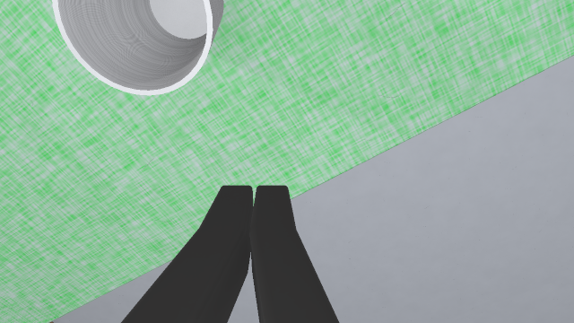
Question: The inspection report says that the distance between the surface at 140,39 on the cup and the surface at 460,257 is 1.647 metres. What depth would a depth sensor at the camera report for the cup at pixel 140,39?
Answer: 0.318 metres.

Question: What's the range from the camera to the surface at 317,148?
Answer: 0.417 metres.

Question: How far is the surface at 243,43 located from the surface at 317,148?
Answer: 0.139 metres.

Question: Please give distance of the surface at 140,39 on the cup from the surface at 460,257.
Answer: 1.647 metres.

